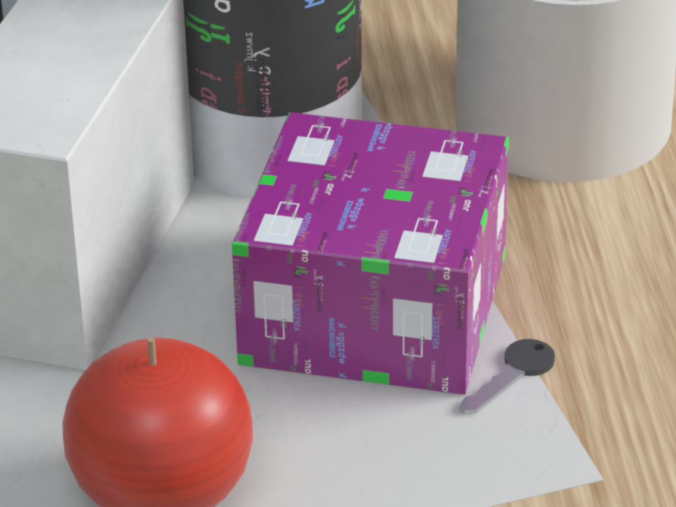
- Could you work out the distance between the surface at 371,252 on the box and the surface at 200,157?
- I get 152mm.
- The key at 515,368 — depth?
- 914mm from the camera.
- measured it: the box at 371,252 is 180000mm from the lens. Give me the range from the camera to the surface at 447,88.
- Depth: 1073mm.
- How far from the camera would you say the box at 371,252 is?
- About 880mm, going by the photo. Is 180000mm a typo?
